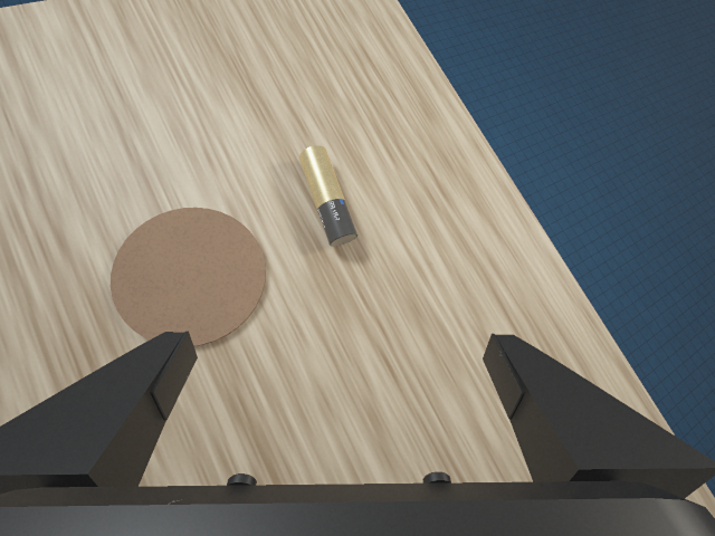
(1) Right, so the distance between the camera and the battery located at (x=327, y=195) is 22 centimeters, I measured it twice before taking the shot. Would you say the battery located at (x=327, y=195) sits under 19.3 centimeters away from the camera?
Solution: no
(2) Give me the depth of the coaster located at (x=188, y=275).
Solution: 20.6 centimeters
